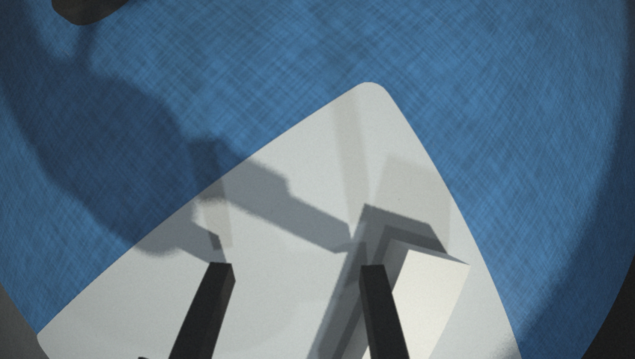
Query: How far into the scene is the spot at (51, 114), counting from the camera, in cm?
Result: 11.7
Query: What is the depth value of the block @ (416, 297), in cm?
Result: 11.8
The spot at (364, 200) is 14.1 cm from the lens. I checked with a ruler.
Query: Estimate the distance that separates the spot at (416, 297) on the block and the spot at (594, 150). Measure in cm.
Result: 23.7
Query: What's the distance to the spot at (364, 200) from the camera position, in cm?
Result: 14.1
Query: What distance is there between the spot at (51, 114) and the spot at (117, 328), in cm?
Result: 14.9
